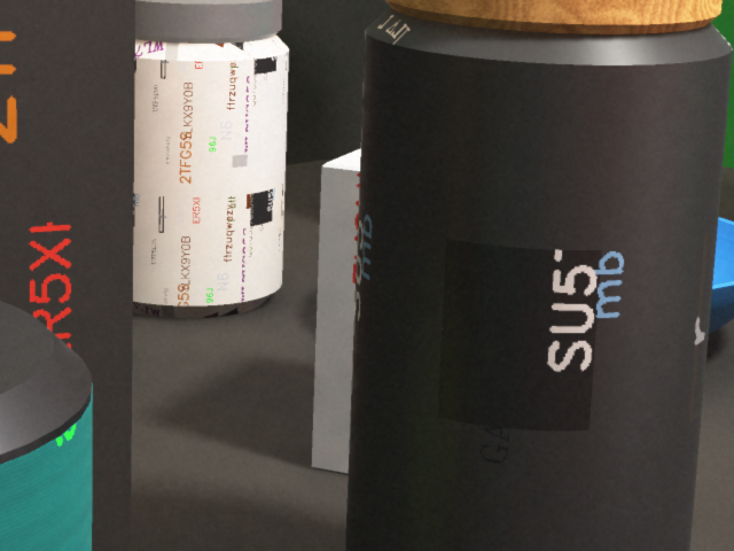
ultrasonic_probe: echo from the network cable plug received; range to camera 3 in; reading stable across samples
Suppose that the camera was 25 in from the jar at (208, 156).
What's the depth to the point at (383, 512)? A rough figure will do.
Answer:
Approximately 15 in.
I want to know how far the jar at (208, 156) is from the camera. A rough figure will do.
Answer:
25 in.
